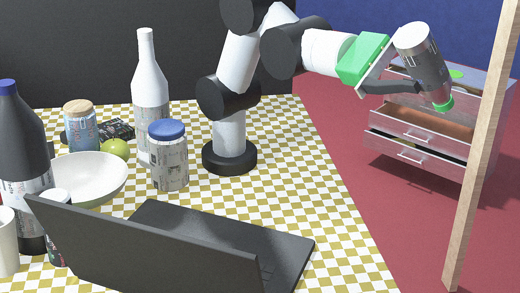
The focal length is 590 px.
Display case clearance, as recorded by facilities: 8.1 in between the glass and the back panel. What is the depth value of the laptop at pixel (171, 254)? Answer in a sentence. That's 30.9 in.
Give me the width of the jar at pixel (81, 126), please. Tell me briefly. Close to 2.5 in.
